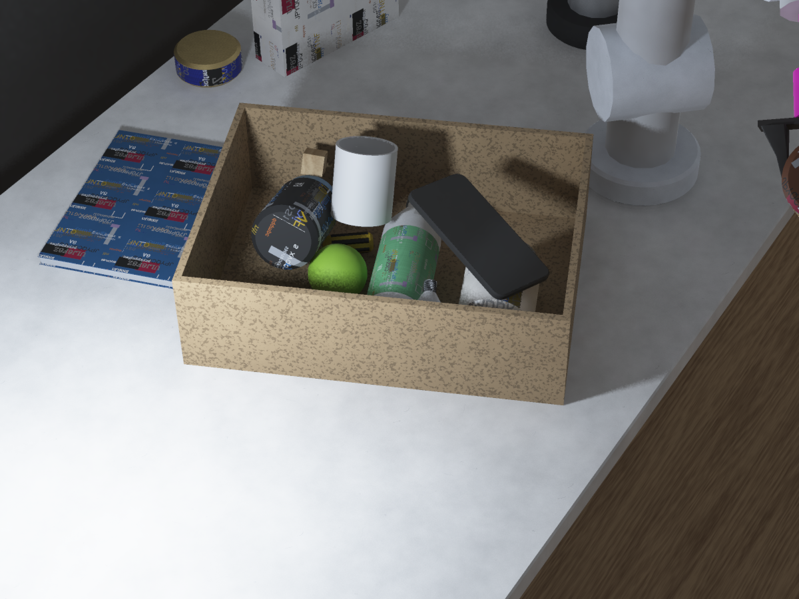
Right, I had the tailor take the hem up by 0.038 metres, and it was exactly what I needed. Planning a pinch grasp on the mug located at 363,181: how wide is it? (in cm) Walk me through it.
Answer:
Depth ≈ 179.9 cm
Edge pixels: (333, 179), (394, 183)
Apparent size = √((394 - 333)² + (183 - 179)²) = 61 px
Focal length ≈ 1680 px
Real size = depth × apparent size / focal length = 179.9 × 61 / 1680 = 6.5 cm
